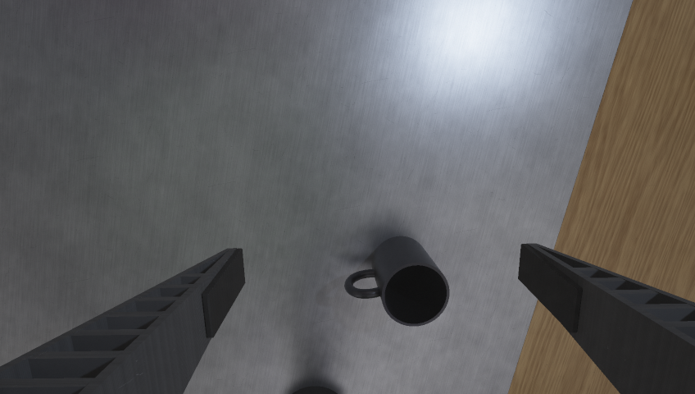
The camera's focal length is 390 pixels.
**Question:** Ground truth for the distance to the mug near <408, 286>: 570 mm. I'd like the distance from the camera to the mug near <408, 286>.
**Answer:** 570 mm

